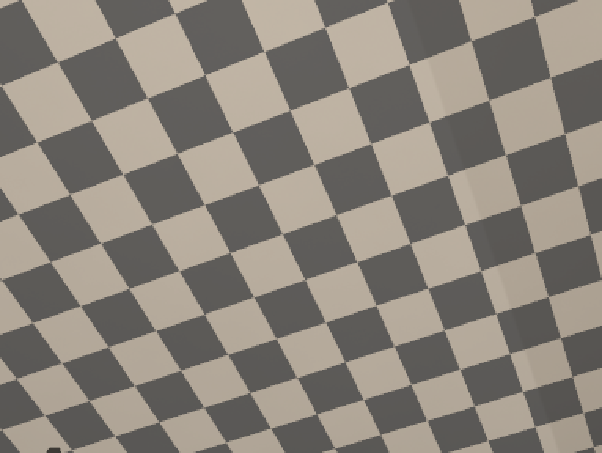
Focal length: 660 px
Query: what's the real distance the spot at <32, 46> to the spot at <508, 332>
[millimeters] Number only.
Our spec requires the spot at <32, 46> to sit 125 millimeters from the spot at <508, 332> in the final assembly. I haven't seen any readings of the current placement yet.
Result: 222
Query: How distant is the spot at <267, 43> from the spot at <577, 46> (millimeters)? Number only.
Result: 111
